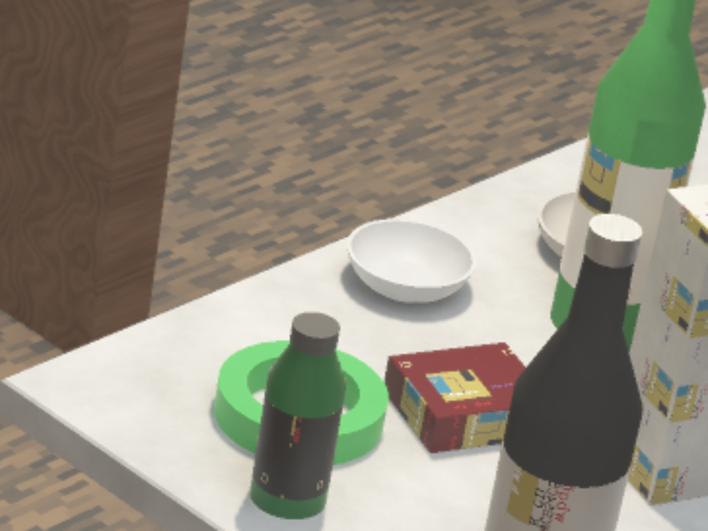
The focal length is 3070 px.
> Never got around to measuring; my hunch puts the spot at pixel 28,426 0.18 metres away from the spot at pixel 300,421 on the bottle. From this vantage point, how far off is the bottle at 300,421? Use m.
around 1.9 metres
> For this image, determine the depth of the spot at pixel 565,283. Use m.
around 2.17 metres
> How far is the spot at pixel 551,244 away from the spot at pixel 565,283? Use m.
around 0.08 metres
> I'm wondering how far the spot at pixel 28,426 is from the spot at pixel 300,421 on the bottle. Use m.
around 0.22 metres
